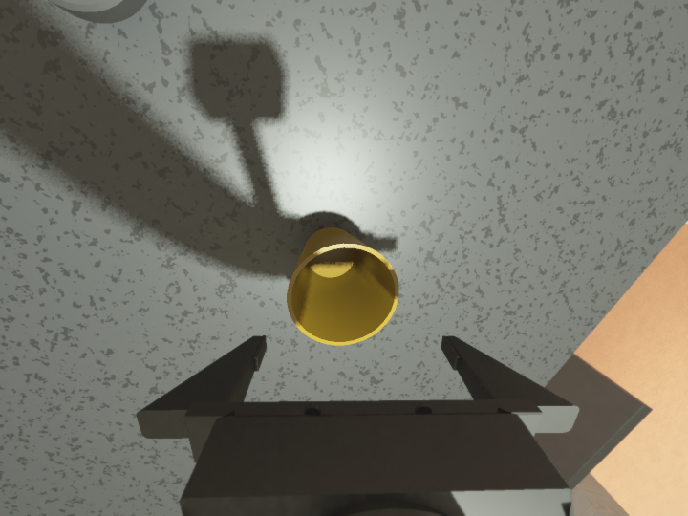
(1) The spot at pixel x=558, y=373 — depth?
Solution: I'd say 48.2in.
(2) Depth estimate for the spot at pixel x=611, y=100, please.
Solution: 11in.
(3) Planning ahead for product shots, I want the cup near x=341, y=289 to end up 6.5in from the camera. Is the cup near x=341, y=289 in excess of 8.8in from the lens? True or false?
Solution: True
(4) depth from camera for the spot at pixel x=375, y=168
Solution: It's about 10.6in away.
